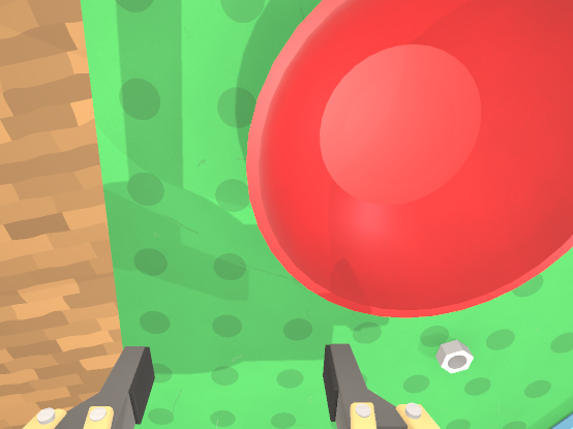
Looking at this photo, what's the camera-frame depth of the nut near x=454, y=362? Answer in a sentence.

Measured from the camera, the nut near x=454, y=362 is 0.187 m away.

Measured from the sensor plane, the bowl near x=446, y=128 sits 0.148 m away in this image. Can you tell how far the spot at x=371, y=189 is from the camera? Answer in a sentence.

Measured from the camera, the spot at x=371, y=189 is 0.157 m away.

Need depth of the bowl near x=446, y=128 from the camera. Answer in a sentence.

The z-distance from the camera to the bowl near x=446, y=128 is 0.148 m.

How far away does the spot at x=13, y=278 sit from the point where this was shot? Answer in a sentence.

Along the camera's viewing axis, the spot at x=13, y=278 is 1.111 m out.

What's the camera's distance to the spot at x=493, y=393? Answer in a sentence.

In camera coordinates, the spot at x=493, y=393 has a depth of 0.221 m.

